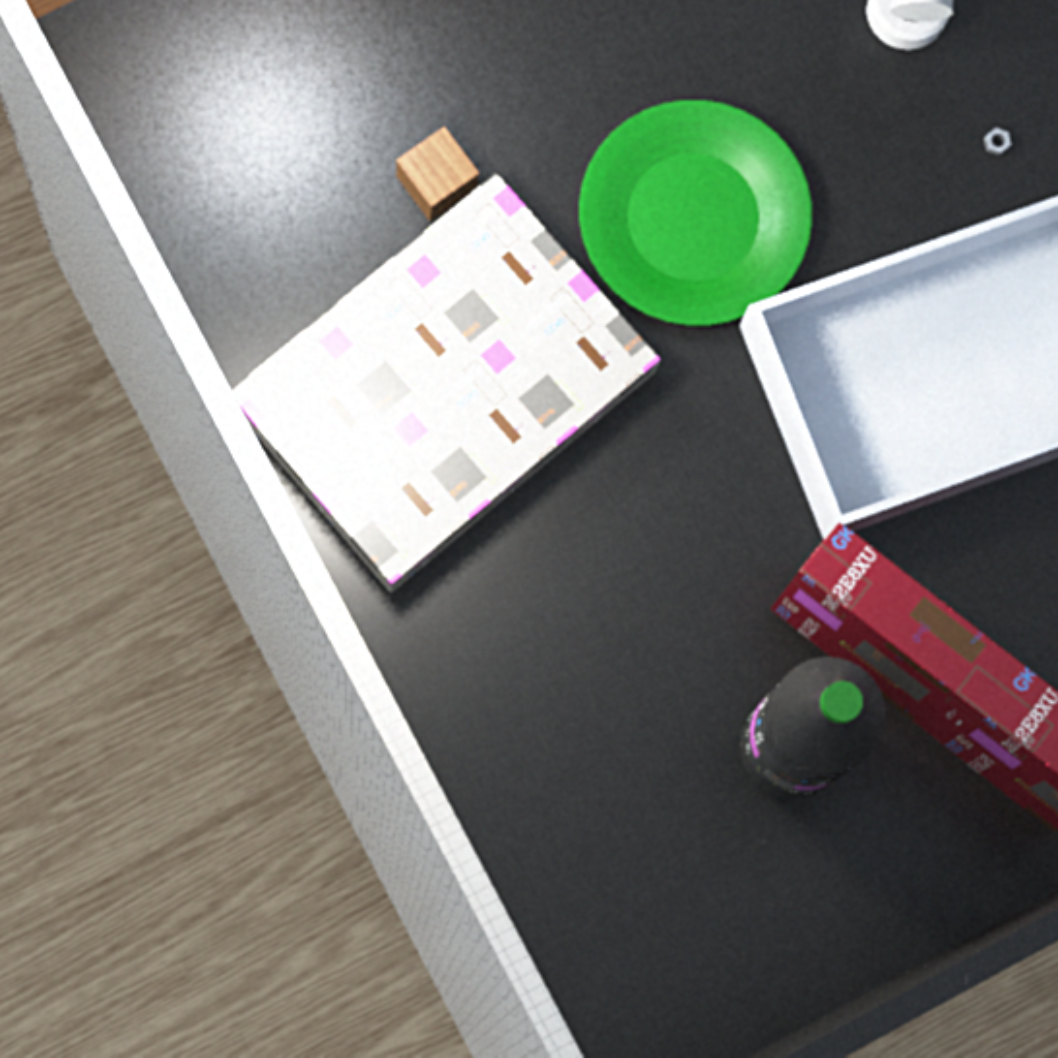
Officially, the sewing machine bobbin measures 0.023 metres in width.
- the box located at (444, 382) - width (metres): 0.3
